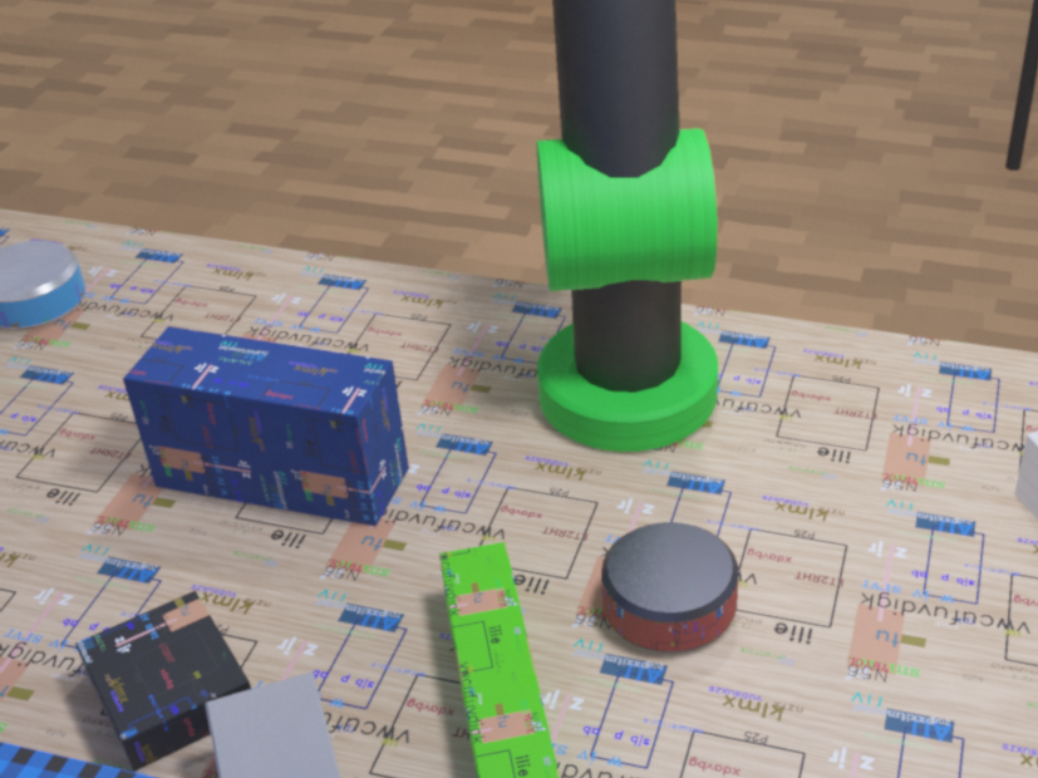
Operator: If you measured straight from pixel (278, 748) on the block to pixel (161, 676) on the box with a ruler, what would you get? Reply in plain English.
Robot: Around 4.1 inches, point to point.
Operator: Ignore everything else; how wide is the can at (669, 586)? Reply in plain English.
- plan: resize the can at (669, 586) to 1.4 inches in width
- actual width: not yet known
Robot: 3.2 inches or so.
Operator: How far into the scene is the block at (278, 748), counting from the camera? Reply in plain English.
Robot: Somewhere near 29.9 inches.
